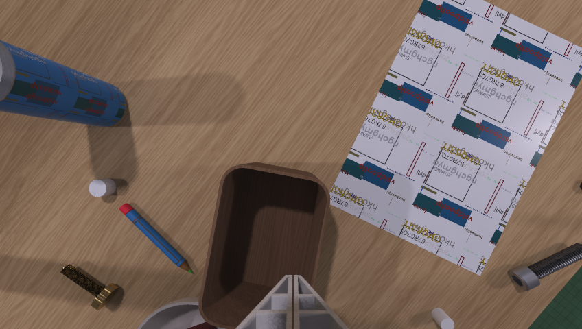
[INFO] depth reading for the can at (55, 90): 223 millimetres
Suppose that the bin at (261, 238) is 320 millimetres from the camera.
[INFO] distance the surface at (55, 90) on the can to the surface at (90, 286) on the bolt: 226 millimetres
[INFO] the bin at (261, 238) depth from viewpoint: 320 millimetres
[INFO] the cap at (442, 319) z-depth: 304 millimetres
